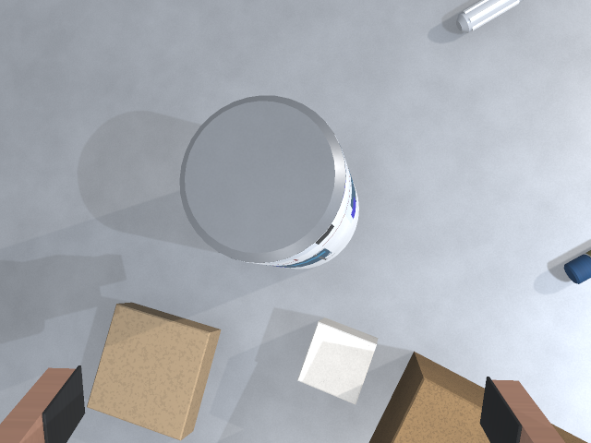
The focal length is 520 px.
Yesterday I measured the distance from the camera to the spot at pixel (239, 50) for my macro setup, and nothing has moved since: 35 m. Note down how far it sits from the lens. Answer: It looks closer to 35 cm, so I'd double-check that 35 m.
